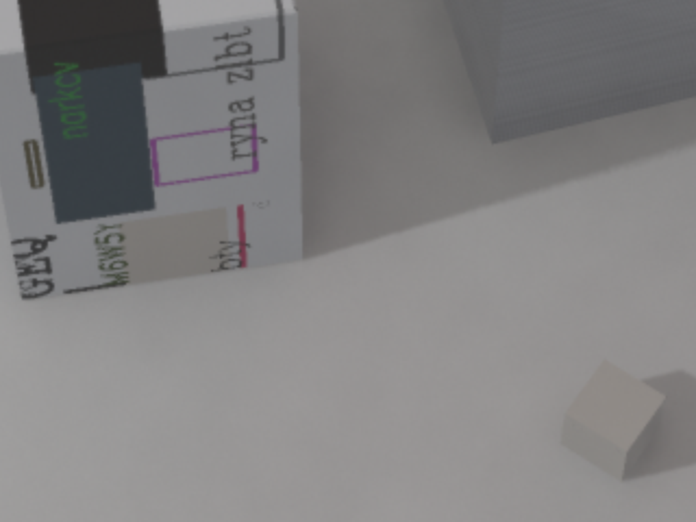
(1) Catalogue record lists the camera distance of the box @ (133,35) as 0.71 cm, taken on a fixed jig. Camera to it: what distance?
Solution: It looks closer to 0.708 meters, so I'd double-check that 0.71 cm.
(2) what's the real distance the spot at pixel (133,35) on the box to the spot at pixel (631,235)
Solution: 0.17 meters
